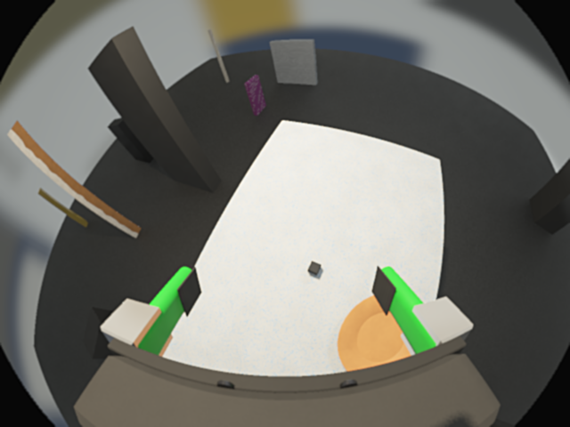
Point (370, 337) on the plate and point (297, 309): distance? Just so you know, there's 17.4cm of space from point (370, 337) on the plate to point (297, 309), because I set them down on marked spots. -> 17.4cm
